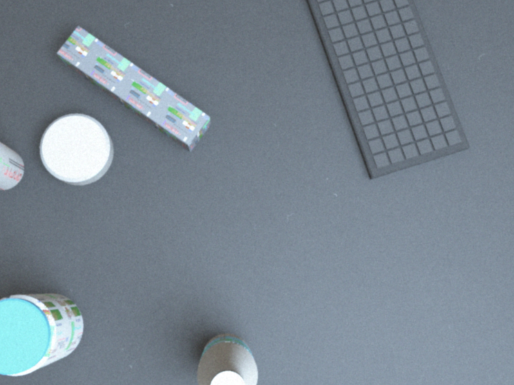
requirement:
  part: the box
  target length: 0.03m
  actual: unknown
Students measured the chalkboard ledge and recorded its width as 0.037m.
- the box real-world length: 0.204m
